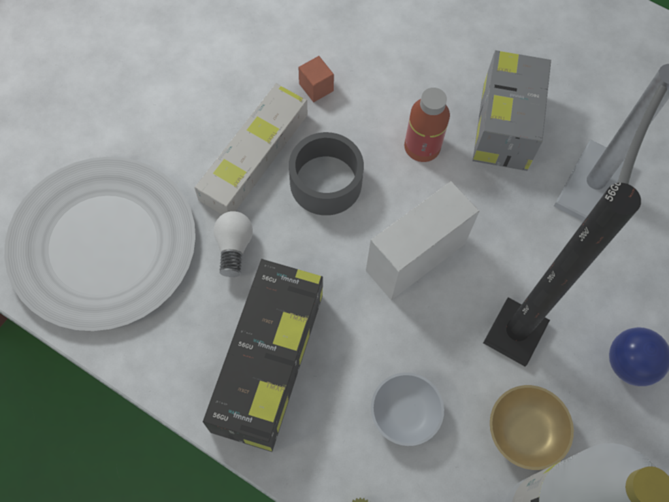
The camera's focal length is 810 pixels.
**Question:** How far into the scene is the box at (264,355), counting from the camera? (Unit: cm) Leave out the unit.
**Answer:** 87.1

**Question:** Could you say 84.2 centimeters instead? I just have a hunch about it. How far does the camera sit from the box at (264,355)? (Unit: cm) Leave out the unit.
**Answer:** 87.1

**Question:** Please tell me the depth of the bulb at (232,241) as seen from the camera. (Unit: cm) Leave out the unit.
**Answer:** 95.3

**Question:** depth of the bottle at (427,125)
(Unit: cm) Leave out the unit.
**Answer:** 96.7

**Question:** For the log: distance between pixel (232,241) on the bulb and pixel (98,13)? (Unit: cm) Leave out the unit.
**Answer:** 41.6

